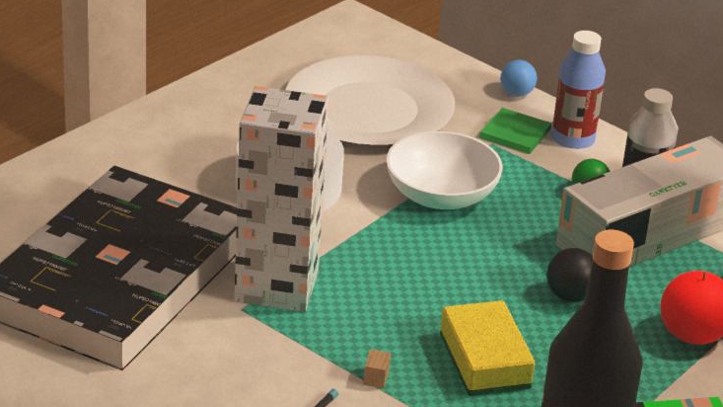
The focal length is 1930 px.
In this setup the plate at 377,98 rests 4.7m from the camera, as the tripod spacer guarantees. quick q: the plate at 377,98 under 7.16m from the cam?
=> yes
